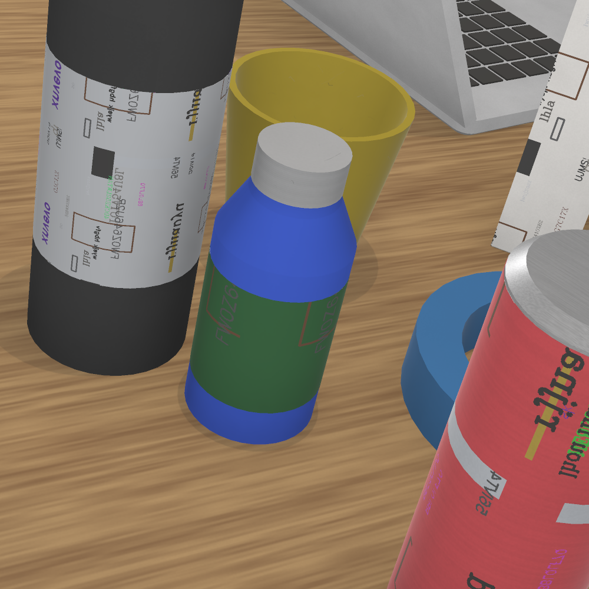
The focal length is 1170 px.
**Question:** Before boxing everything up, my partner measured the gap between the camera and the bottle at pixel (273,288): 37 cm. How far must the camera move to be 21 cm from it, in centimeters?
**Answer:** 16 cm

